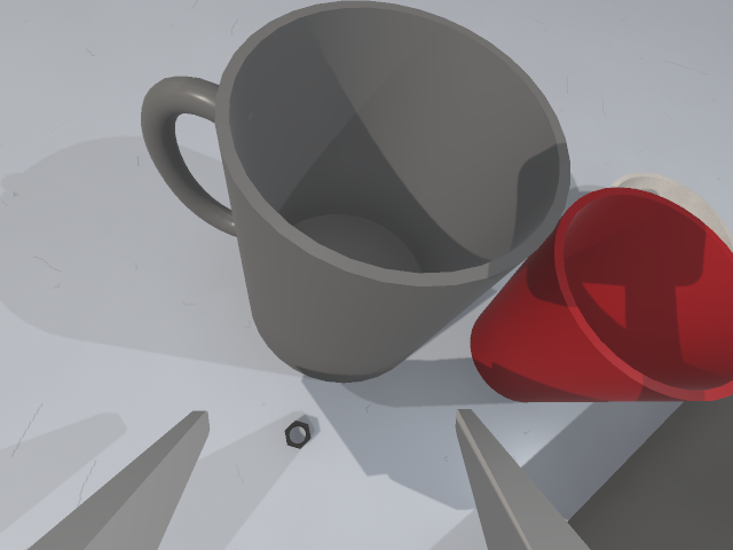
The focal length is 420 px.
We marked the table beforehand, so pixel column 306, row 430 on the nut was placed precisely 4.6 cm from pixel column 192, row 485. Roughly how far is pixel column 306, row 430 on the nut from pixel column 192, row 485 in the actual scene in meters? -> 0.046 m.
